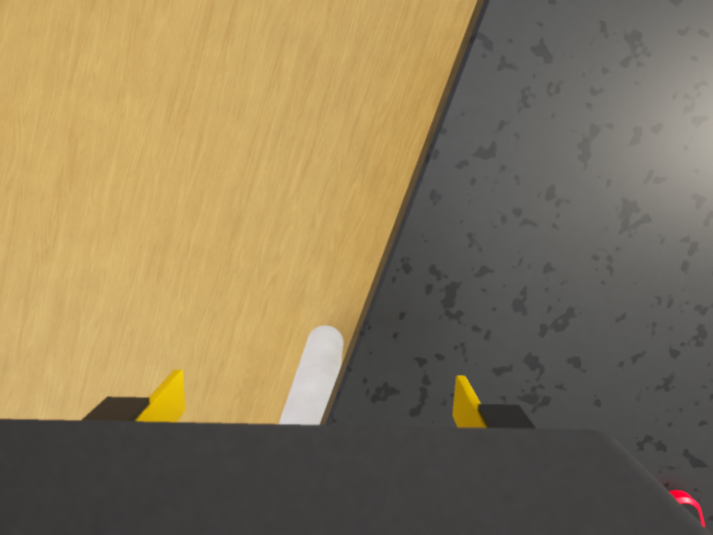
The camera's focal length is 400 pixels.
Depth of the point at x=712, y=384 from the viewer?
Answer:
20.4 centimetres
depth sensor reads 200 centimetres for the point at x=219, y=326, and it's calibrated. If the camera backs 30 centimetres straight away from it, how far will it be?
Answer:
230 centimetres
